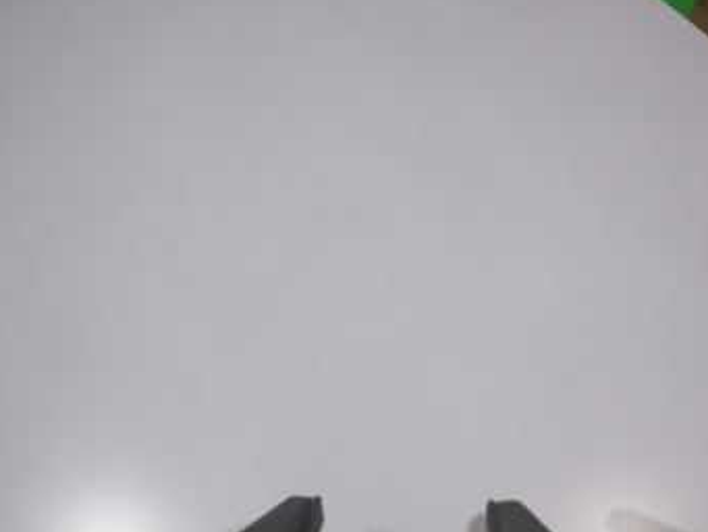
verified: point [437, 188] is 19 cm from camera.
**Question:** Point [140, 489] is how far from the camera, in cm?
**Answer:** 14.6 cm

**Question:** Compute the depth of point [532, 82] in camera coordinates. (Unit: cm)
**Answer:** 21.7 cm

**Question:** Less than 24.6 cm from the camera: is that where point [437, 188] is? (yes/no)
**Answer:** yes

